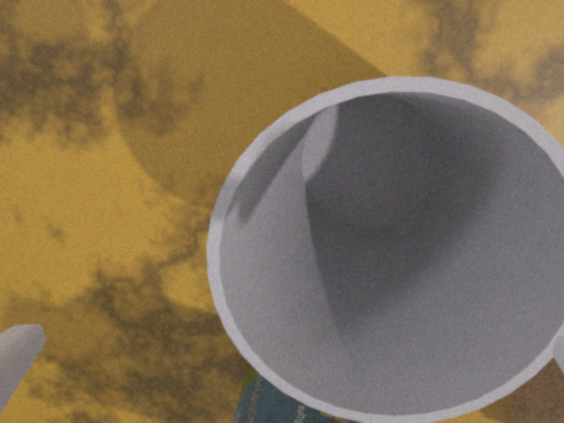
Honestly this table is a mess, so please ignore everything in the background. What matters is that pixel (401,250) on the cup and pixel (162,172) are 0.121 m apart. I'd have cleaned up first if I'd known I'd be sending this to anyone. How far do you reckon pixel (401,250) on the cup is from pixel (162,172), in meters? 0.121
